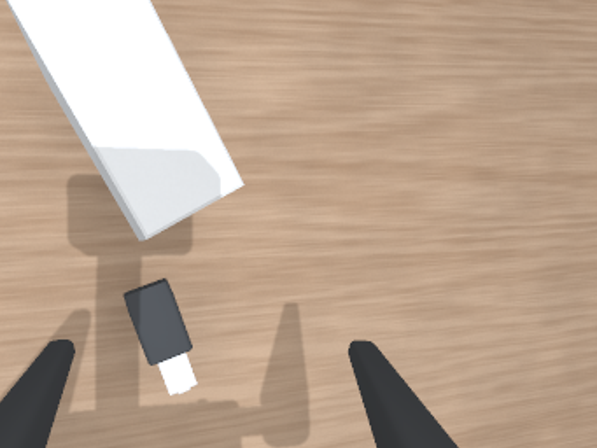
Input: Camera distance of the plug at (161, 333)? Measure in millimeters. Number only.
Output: 139
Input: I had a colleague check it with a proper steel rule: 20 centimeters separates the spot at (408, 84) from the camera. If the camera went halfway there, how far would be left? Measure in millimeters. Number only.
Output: 100
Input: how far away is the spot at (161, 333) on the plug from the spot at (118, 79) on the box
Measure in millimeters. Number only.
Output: 88
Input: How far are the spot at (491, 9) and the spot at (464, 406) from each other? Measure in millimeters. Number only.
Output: 184
